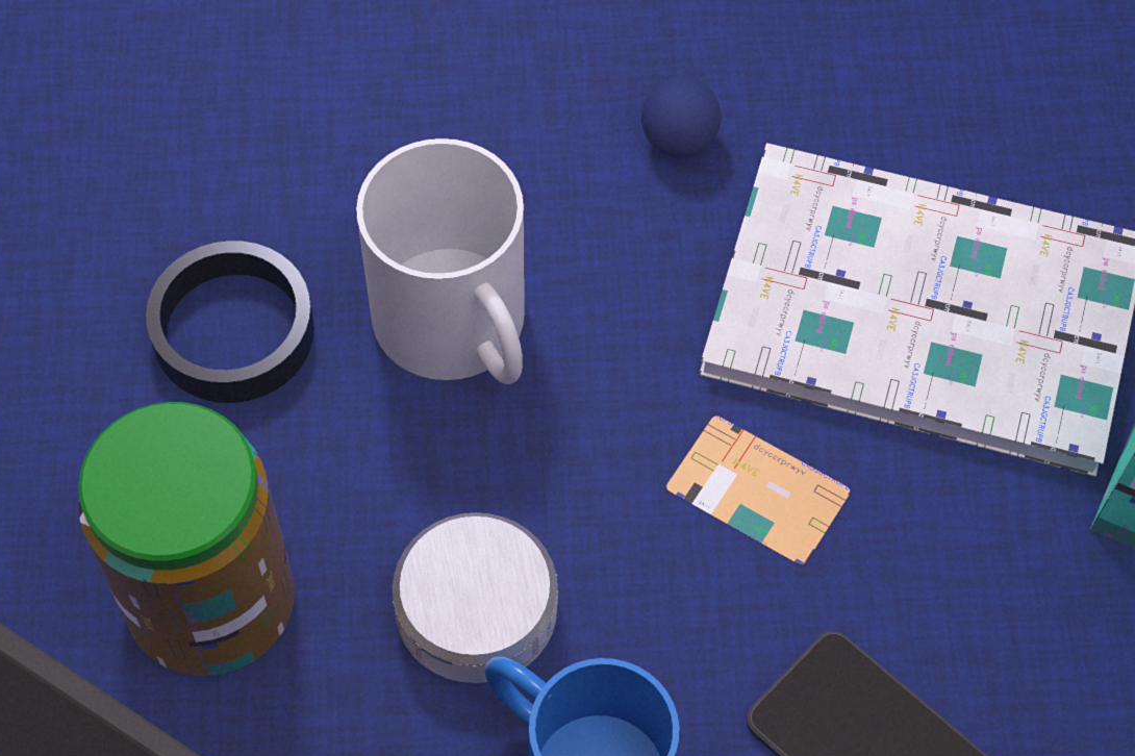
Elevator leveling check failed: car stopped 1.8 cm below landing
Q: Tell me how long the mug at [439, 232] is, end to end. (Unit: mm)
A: 134 mm
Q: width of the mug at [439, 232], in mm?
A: 84 mm
